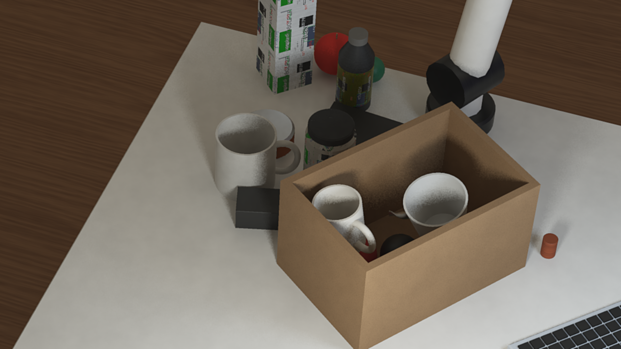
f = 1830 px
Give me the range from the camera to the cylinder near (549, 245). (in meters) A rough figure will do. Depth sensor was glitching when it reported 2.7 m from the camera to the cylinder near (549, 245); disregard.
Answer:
Depth: 2.6 m.
